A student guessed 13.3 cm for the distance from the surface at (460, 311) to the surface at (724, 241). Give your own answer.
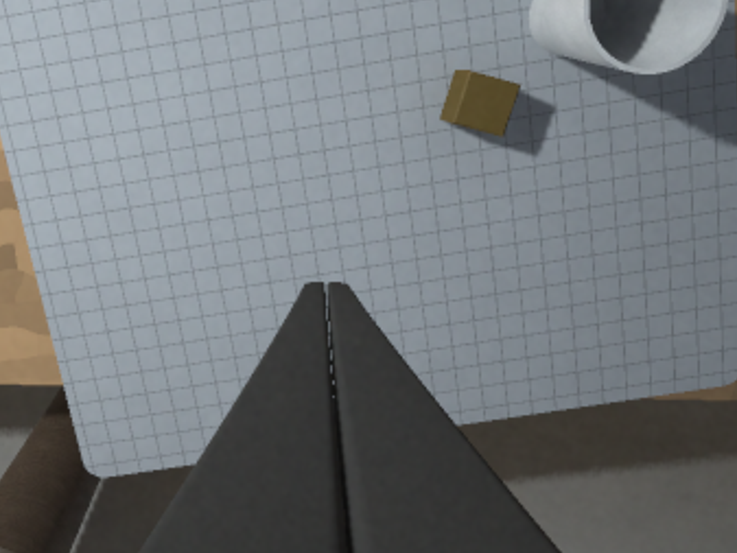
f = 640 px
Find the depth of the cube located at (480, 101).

About 41.8 cm from the camera.

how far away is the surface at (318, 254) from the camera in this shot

That's 47.3 cm.

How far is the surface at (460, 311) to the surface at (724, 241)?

Roughly 19.8 cm.

